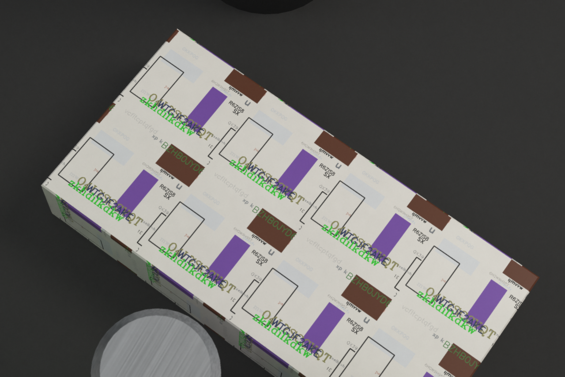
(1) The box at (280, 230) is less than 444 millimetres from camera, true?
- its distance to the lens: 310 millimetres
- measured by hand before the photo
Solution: yes
